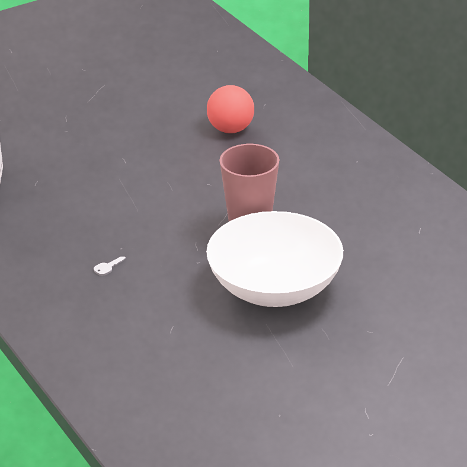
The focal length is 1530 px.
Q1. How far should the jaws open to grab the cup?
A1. About 0.07 meters.

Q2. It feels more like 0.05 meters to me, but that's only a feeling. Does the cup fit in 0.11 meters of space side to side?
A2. Yes.

